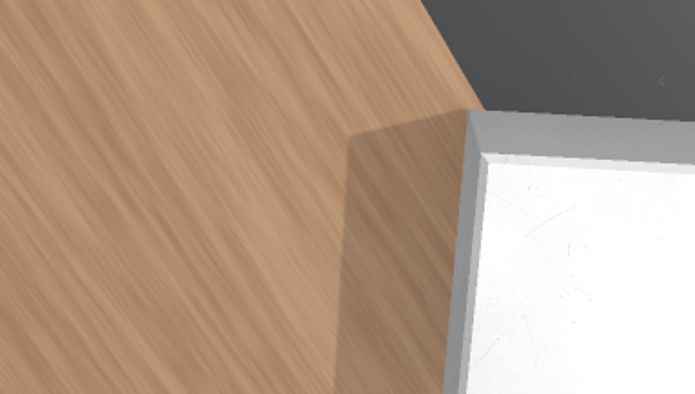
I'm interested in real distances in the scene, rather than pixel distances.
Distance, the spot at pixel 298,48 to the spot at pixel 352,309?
Approx. 55 millimeters
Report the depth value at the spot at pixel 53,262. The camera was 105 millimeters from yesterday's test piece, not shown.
Approx. 268 millimeters
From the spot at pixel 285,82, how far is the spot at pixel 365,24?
Approx. 19 millimeters
